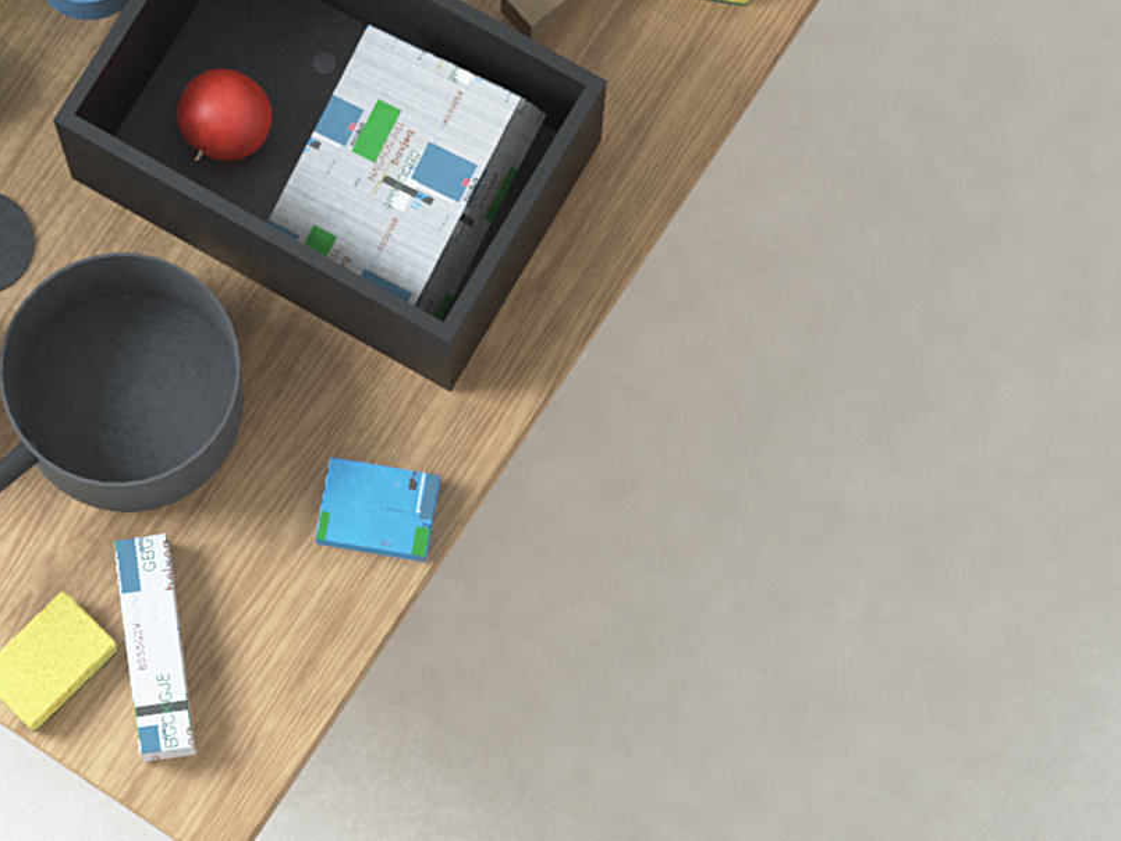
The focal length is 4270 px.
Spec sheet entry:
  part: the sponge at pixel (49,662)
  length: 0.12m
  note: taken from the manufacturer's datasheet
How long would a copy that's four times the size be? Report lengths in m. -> 0.48
